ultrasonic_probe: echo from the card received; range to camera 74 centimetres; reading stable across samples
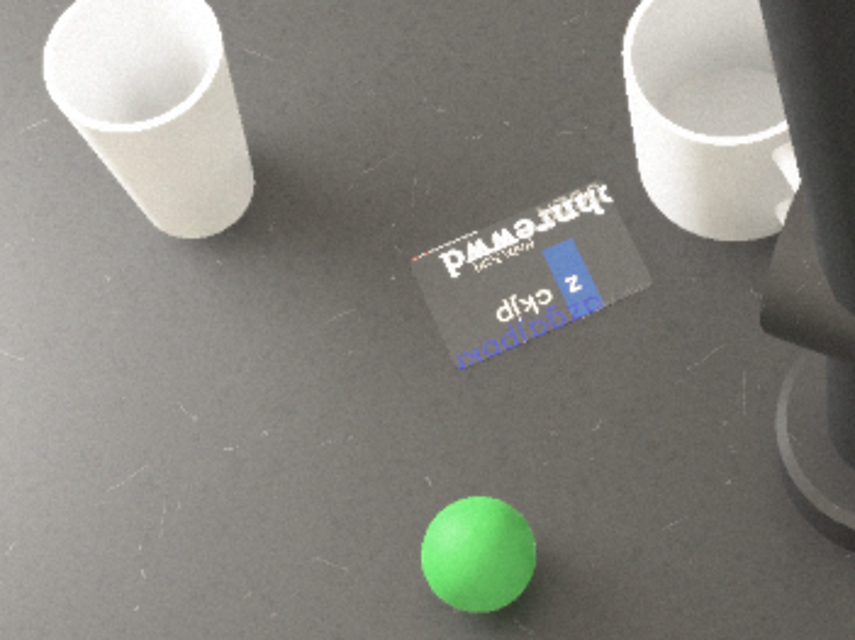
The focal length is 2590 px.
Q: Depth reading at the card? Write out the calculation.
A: Distance = 74.0 cm (your figure)
So the depth is 74.0 cm.
